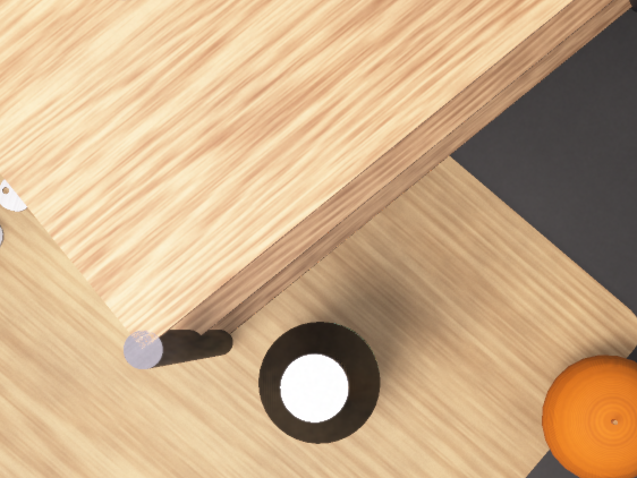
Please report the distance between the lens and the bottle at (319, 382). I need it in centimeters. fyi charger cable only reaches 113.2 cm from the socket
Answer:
90.8
